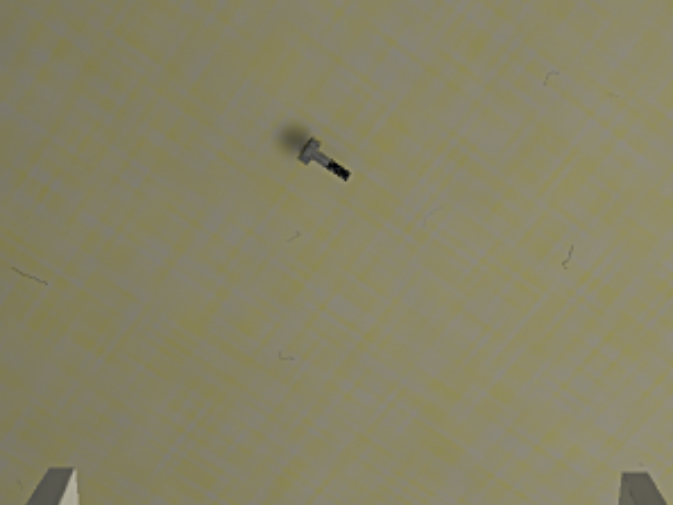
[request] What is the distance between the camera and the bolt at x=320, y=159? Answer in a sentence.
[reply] The distance from the camera to the bolt at x=320, y=159 is 355 mm.
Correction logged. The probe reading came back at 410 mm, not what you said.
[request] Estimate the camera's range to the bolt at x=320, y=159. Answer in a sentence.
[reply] The camera is separated from the bolt at x=320, y=159 by 410 mm.
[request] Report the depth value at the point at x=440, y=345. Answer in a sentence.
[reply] The scene depth at the point at x=440, y=345 is 452 mm.
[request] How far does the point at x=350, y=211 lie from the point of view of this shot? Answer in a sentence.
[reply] The point at x=350, y=211 is at a depth of 427 mm.
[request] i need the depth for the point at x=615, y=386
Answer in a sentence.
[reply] The camera sees the point at x=615, y=386 at a depth of 458 mm.
